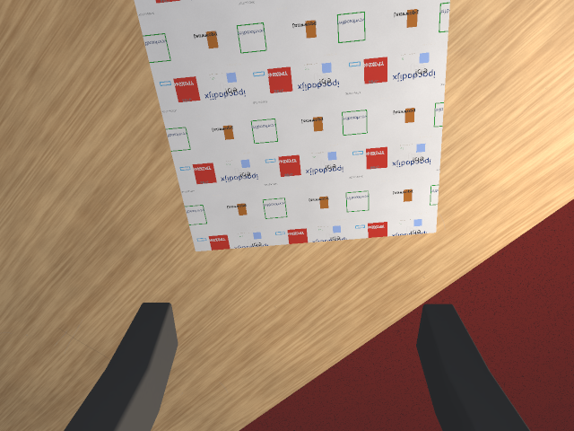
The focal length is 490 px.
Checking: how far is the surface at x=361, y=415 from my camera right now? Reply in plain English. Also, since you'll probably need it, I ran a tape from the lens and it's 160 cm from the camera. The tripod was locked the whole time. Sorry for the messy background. That's given as 160 cm.
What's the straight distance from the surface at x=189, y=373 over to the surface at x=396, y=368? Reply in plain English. Straight line: 110.2 cm.
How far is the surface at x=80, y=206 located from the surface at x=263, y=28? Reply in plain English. 21 cm
